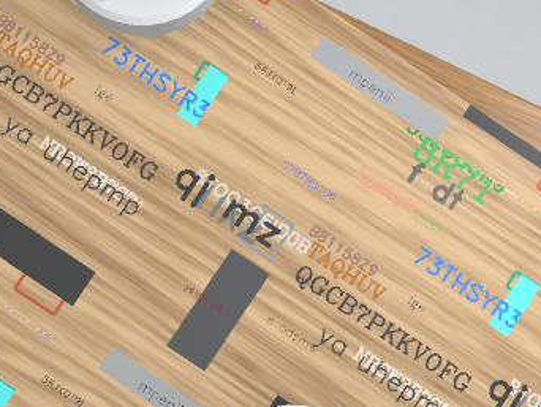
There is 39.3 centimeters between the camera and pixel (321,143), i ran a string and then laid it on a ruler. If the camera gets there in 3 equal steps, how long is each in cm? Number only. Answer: 13.1
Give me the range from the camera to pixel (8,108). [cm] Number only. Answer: 38.7
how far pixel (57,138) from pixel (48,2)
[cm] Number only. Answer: 6
